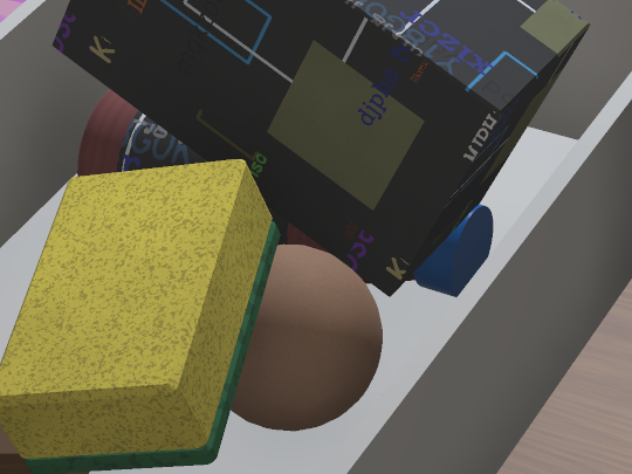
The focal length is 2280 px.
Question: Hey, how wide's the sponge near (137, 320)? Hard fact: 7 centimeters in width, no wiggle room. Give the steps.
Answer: Physical size ≈ 7.0 cm (from the question)
No estimate is needed, so the answer is 7.0 cm.
